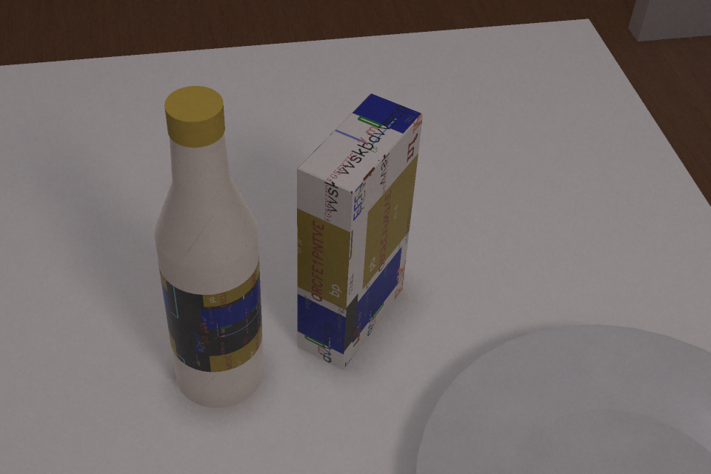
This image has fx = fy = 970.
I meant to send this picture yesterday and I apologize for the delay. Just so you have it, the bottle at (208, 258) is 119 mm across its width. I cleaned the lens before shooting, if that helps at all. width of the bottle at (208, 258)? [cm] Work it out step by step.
Actual size = 11.9 cm (as stated)
No estimate is needed, so the answer is 11.9 cm.
